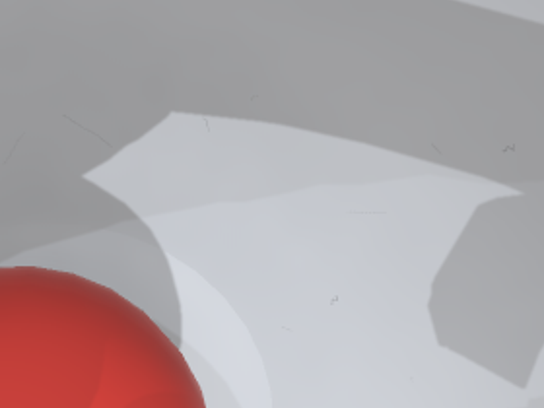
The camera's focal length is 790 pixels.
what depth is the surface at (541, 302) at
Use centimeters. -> Somewhere near 11.4 cm.
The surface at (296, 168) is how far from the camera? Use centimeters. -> Roughly 12 cm from the viewpoint.
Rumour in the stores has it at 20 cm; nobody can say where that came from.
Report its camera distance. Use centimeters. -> About 12 cm from the camera.
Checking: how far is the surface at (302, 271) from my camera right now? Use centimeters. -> I'd estimate 13.3 cm.
